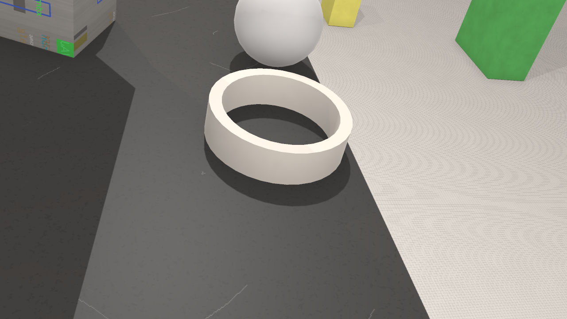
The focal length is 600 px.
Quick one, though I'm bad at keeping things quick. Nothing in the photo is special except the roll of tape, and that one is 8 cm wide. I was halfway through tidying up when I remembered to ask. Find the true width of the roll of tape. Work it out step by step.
Actual size = 8.0 cm (as stated)
There's nothing to calculate: the width is 8.0 cm.
